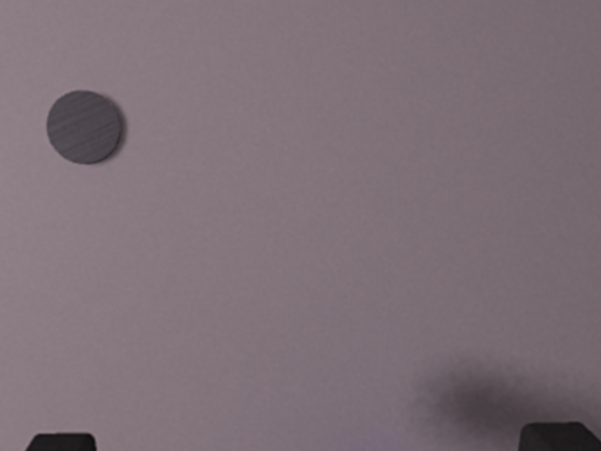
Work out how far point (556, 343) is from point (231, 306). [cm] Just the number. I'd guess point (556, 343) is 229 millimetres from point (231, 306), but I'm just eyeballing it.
12.1
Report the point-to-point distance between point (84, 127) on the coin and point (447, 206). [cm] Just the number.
13
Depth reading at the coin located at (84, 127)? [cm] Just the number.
16.1
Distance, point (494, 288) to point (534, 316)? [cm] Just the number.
1.9
